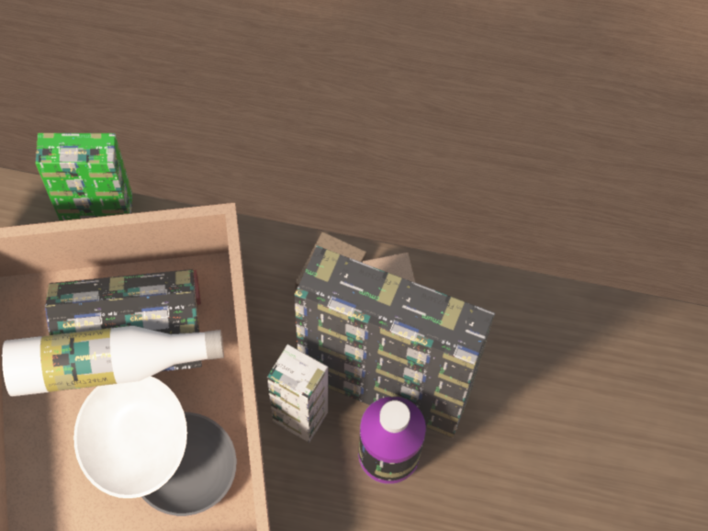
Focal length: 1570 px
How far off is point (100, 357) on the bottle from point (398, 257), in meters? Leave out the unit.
0.37
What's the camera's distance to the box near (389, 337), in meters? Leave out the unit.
1.54
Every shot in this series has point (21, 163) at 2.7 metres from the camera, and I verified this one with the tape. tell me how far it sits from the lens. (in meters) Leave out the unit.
2.7
